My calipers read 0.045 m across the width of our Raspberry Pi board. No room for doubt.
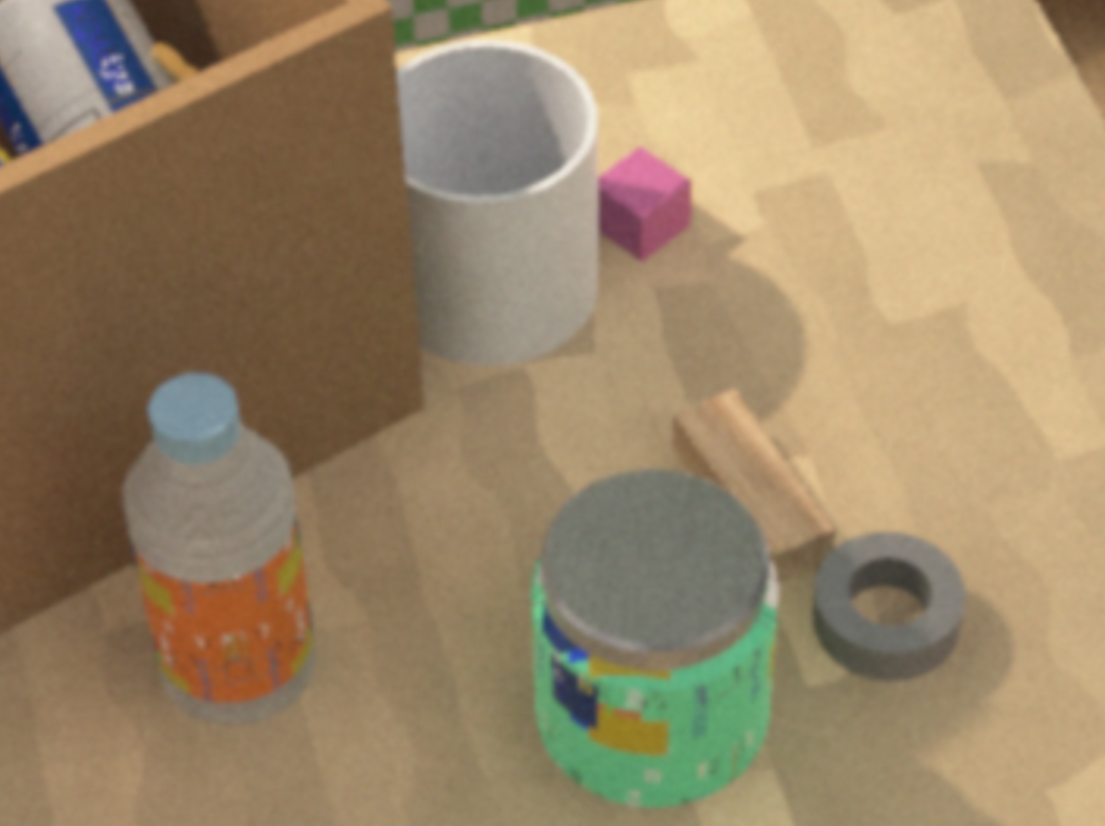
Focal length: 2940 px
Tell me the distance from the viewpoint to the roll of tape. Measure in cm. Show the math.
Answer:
Actual size ≈ 5.6 cm
Edge pixels: (815, 606), (962, 606)
Size in the image = 962 - 815 = 147 px
Depth = focal length * actual size / size in the image = 2940 * 5.6 / 147 = 112.0 cm
